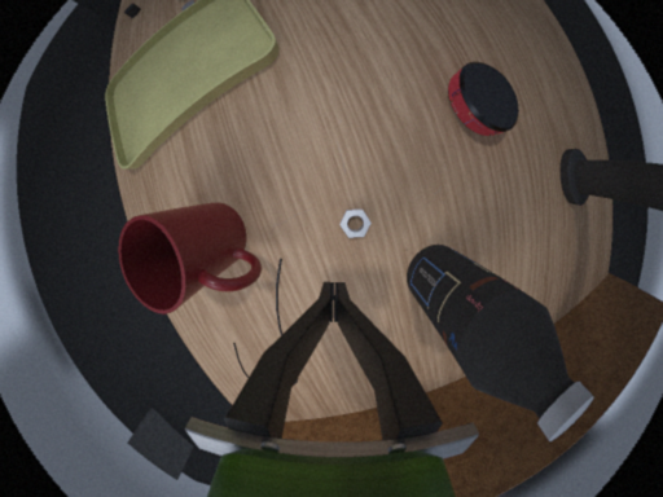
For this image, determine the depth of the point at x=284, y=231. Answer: ~22.9 cm
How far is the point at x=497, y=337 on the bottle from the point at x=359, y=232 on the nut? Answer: ~15.2 cm
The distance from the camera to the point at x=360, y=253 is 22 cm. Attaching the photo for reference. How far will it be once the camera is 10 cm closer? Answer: 12 cm
